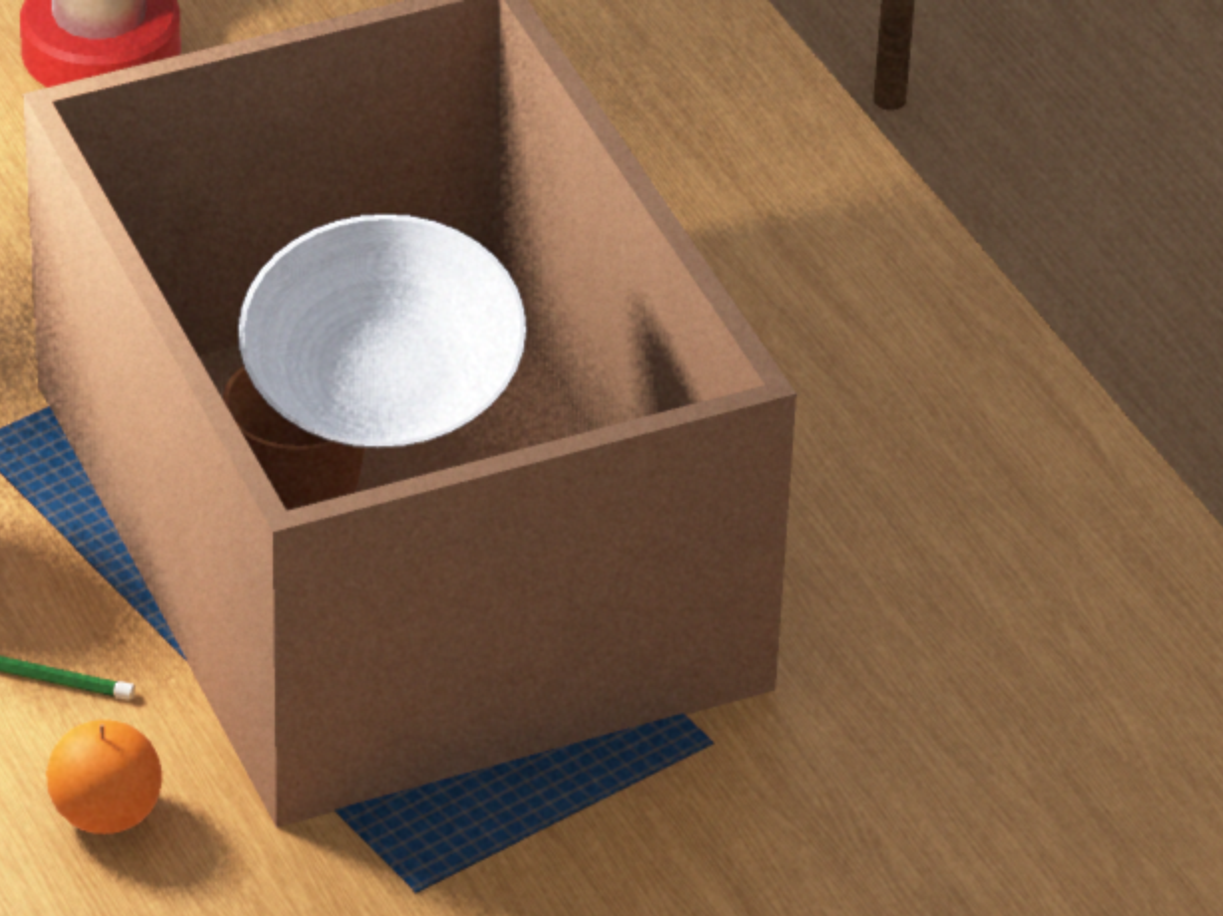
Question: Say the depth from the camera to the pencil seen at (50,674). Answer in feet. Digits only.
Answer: 10.8

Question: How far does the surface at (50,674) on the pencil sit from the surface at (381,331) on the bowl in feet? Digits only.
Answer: 0.9

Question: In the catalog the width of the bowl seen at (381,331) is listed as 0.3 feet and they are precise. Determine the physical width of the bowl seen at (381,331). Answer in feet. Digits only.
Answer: 0.3

